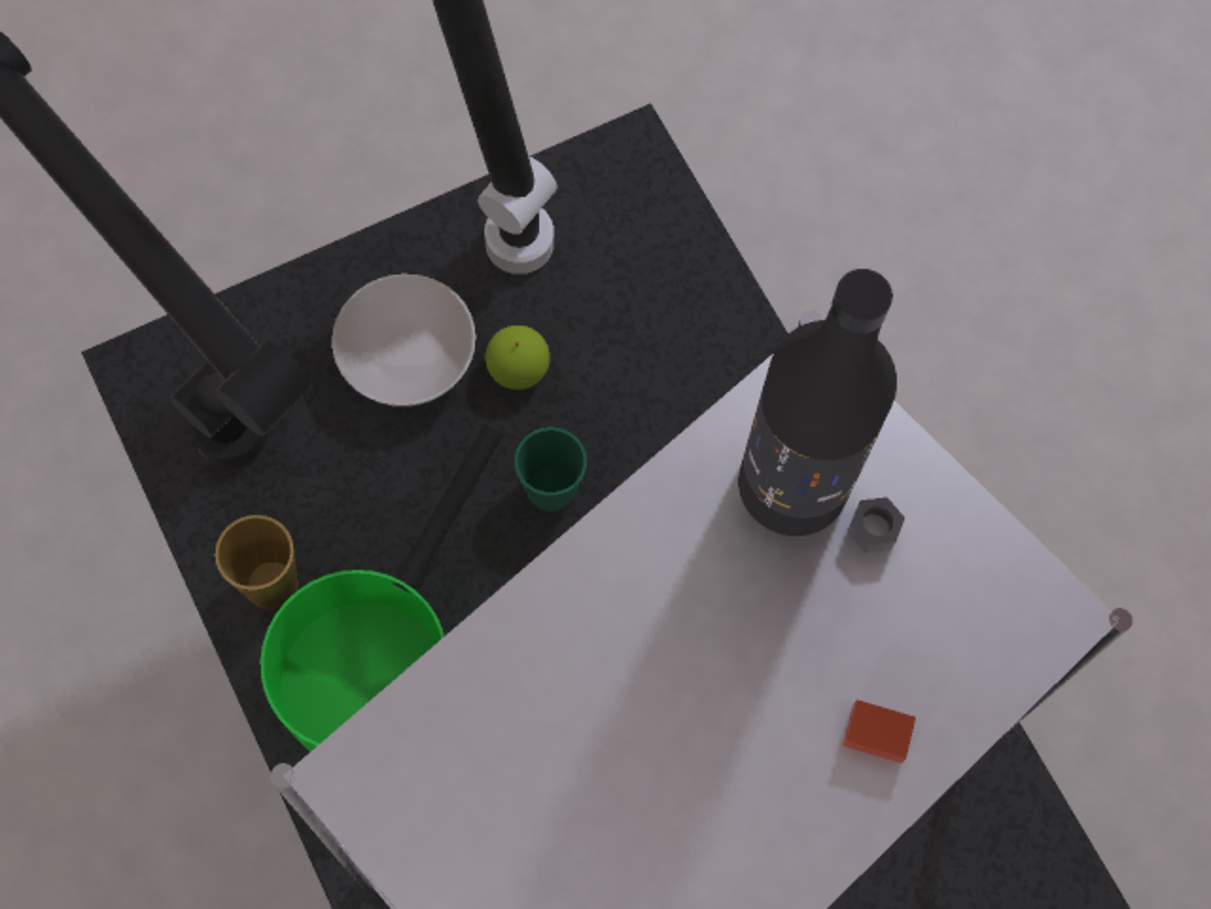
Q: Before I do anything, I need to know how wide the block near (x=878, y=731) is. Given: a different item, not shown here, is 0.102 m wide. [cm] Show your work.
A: Distance ≈ 115.2 cm
Opposite edges: (848, 722), (909, 740)
Apparent size = sqrt((909 - 848)^2 + (740 - 722)^2) = 64 px
Focal length ≈ 1790 px
True size = distance * apparent size / focal length = 115.2 * 64 / 1790 = 4.1 cm
